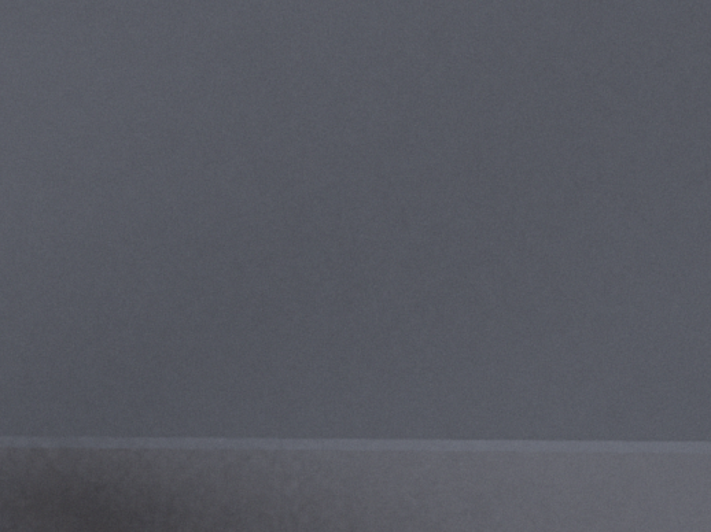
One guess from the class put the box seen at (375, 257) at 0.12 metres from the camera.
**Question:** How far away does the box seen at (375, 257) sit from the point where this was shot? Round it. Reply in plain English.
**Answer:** The range from the camera to the box seen at (375, 257) is 0.27 metres.

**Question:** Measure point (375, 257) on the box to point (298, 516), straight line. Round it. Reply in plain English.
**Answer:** The segment joining point (375, 257) on the box and point (298, 516) has a length of 0.03 metres.

